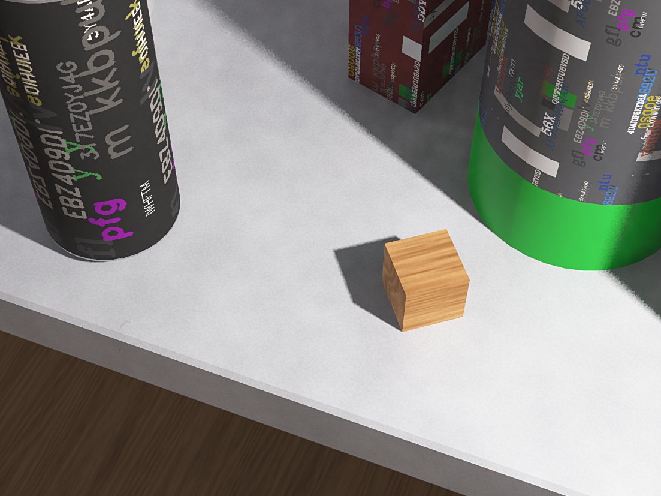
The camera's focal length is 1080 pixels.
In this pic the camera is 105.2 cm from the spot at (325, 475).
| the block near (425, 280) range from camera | 38 cm |
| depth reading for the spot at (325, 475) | 105.2 cm |
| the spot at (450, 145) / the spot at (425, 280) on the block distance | 9.1 cm |
